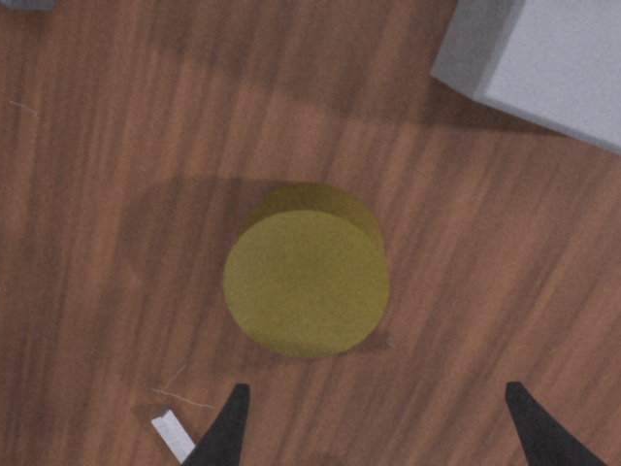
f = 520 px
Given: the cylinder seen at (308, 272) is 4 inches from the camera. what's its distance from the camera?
4 inches.

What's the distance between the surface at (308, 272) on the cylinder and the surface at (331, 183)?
1 inch.

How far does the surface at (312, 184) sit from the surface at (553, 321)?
3 inches.

